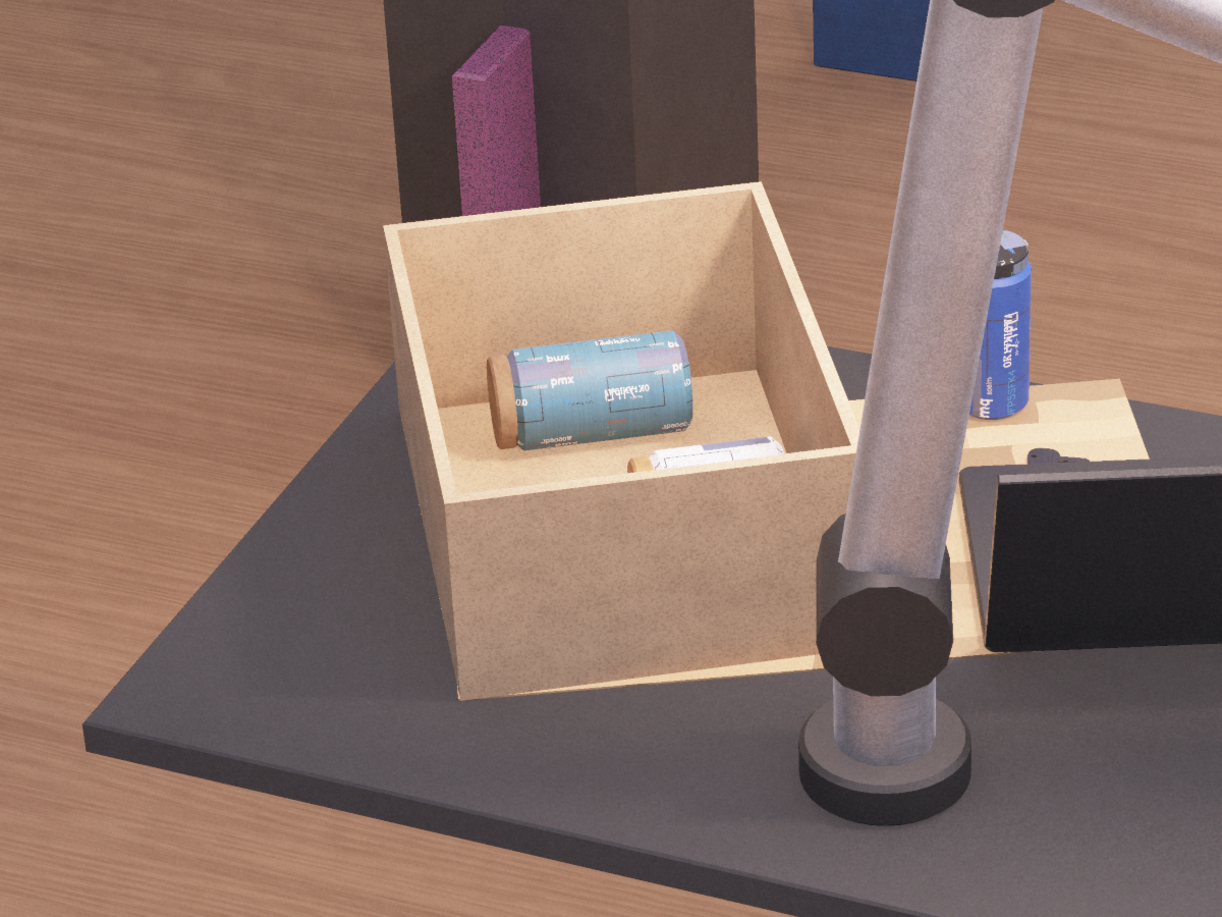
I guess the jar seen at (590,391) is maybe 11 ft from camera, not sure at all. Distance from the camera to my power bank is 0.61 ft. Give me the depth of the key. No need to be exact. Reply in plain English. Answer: I'd estimate 10 ft.
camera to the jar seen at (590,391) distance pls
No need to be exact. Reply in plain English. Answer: Maybe 10 ft.
